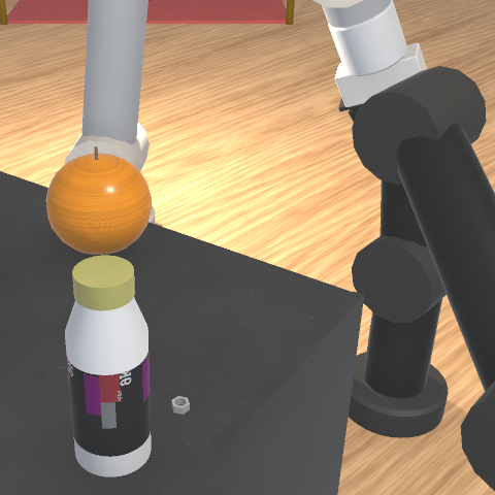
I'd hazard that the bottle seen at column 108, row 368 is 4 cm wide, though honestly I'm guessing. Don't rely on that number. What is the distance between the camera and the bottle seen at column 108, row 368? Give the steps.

True size: about 4.1 cm
Edges: (67, 368), (148, 364)
Apparent size = sqrt((148 - 67)^2 + (368 - 364)^2) = 81 px
Focal length: about 830 px
Distance from the camera = focal length * true size / apparent size = 830 * 4.1 / 81 = 42.0 cm
